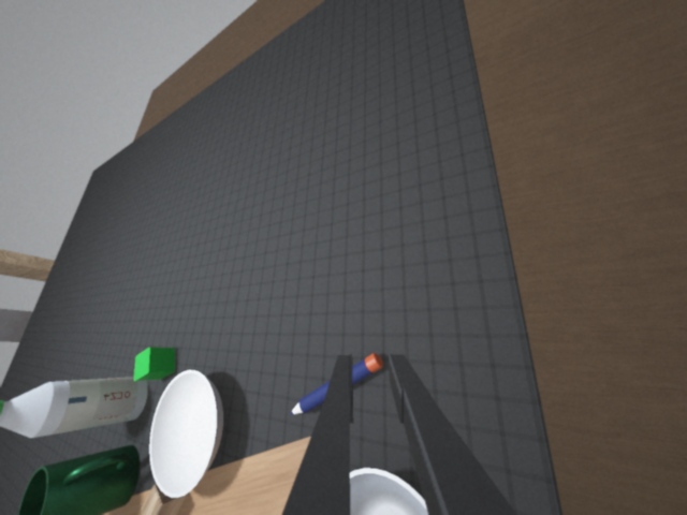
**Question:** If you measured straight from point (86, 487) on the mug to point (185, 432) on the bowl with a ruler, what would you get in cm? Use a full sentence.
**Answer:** Measured in 3D, the distance from point (86, 487) on the mug to point (185, 432) on the bowl is 13.1 cm.

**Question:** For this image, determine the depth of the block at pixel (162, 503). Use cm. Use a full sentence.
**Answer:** The camera depth at the block at pixel (162, 503) is 30 cm.

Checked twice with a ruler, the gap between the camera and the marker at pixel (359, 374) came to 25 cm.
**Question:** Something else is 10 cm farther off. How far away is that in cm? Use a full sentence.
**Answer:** That would be 35 cm.

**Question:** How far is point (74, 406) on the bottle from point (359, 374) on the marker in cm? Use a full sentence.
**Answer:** As the crow flies, point (74, 406) on the bottle to point (359, 374) on the marker is 41.3 cm.

